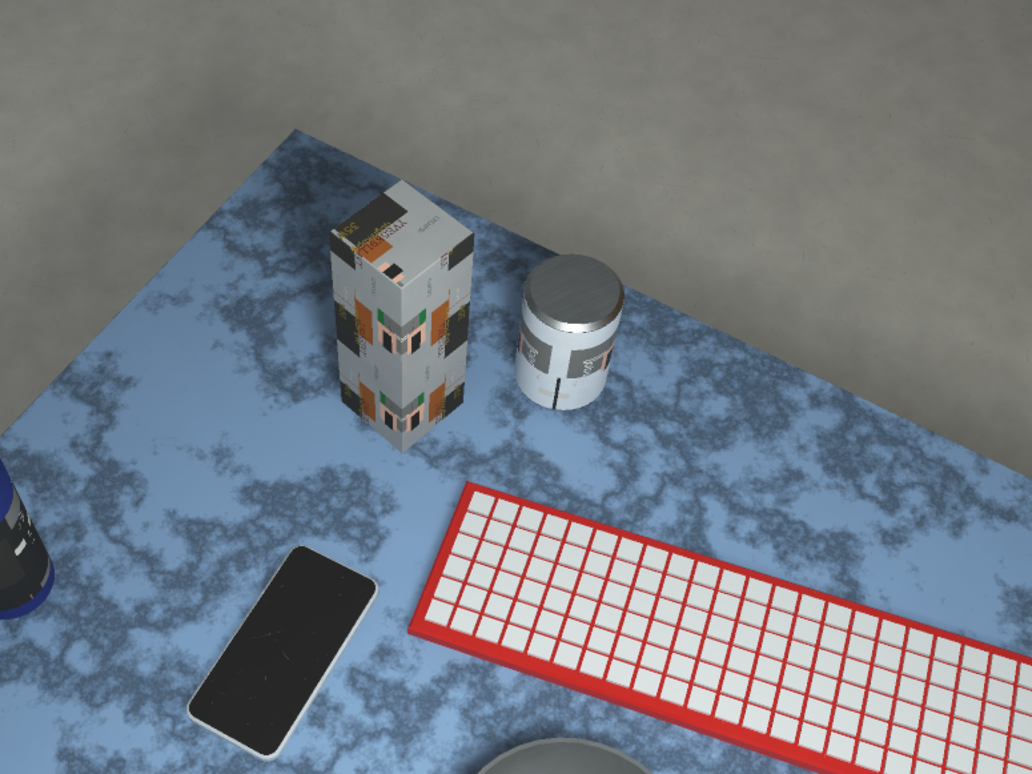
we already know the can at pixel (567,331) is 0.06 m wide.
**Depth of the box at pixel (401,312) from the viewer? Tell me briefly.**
The z-distance from the camera to the box at pixel (401,312) is 0.73 m.

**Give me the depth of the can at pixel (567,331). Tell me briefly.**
The distance from the camera to the can at pixel (567,331) is 0.8 m.

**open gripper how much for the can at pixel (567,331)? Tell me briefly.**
The width across the can at pixel (567,331) works out to 0.06 m.

